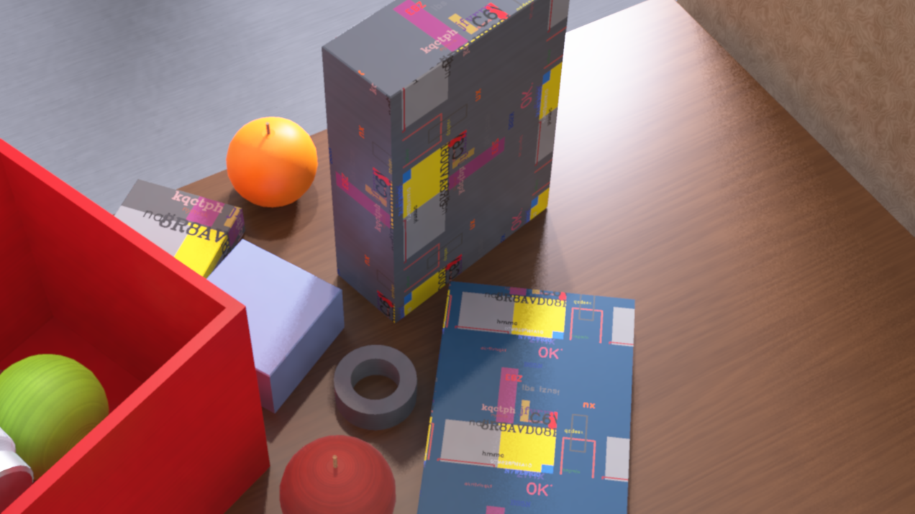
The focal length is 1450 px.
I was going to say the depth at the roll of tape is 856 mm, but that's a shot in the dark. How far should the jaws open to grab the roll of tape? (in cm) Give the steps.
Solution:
Depth ≈ 93.4 cm
Opposite edges: (334, 387), (416, 387)
Span in pixels = 416 - 334 = 82 px
Real span = depth * span in pixels / focal length = 93.4 * 82 / 1450 = 5.3 cm
